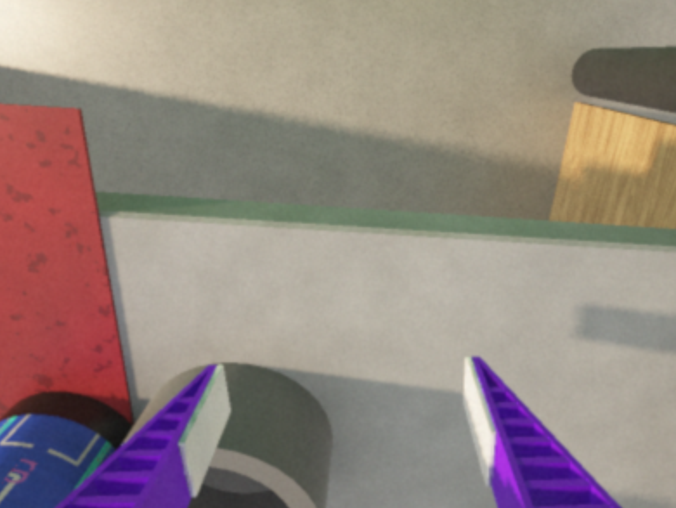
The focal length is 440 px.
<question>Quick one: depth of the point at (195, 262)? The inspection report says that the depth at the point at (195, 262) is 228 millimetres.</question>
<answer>228 millimetres</answer>
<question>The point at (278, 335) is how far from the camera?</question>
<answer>243 millimetres</answer>
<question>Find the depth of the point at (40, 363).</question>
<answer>257 millimetres</answer>
